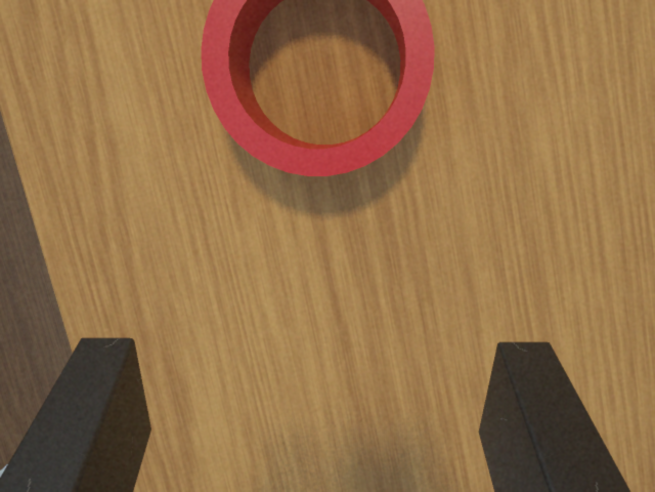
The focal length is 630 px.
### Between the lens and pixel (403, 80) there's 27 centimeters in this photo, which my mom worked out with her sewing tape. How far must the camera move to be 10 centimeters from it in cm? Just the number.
17

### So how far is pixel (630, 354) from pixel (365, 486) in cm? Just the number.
16.4

